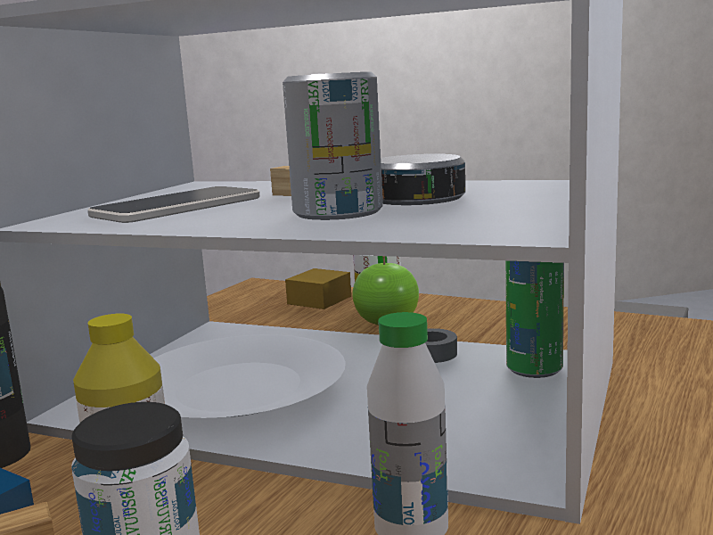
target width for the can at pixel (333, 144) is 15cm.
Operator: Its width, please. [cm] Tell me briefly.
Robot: Looks like 7.1cm.
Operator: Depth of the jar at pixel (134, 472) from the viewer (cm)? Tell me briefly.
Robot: I'd estimate 39.8cm.
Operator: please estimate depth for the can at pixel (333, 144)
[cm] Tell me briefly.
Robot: Estimated at 56.2cm.
